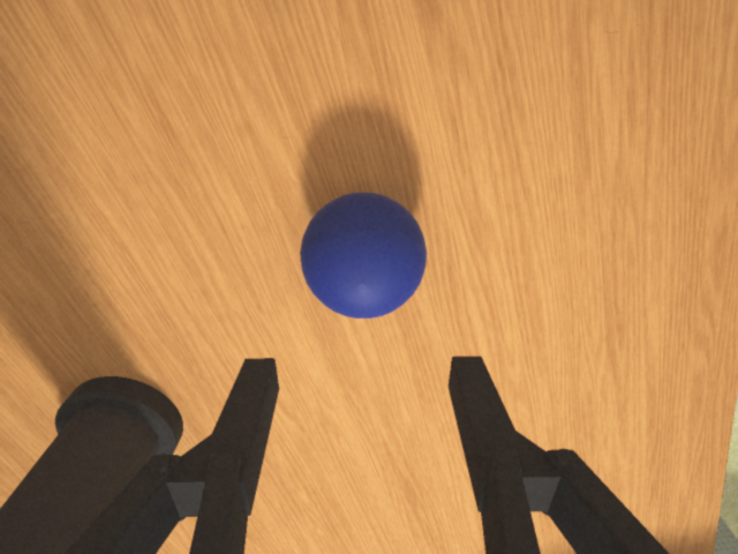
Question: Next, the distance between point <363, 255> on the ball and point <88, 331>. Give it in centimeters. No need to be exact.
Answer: 23 cm

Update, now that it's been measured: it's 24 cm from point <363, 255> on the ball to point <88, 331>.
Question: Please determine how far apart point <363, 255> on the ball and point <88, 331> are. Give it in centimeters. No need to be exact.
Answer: 24 cm

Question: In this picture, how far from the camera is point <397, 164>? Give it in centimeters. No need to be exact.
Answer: 26 cm

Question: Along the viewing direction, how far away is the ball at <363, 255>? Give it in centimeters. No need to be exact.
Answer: 21 cm

